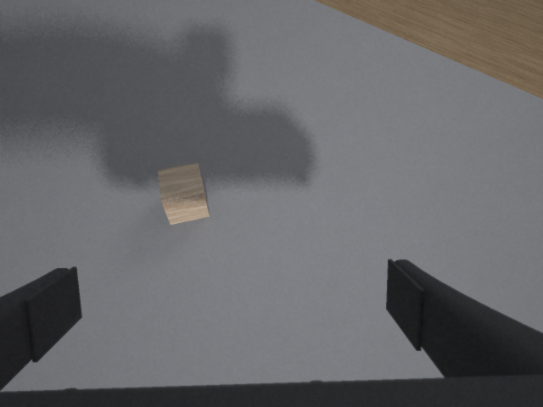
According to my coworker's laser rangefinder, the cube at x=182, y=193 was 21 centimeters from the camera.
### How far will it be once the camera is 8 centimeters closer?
13 centimeters

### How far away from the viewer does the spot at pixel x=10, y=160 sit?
25.5 centimeters

